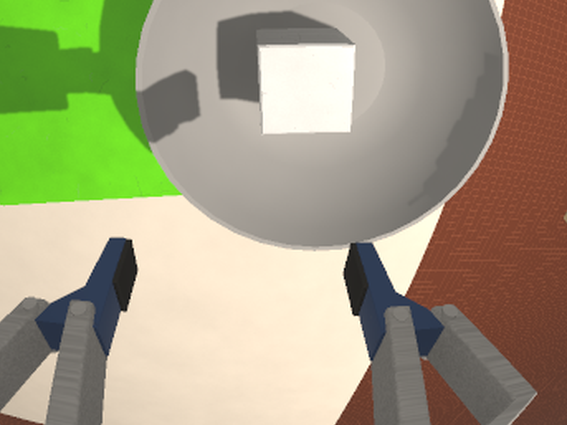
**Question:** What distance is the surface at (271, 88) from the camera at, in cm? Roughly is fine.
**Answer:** Estimated at 17 cm.

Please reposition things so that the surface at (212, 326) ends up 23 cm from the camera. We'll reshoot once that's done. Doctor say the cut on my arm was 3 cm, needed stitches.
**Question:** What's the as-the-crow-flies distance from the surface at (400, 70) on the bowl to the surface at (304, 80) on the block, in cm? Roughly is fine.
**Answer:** About 7 cm.

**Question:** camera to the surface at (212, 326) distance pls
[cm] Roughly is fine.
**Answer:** Depth: 35 cm.

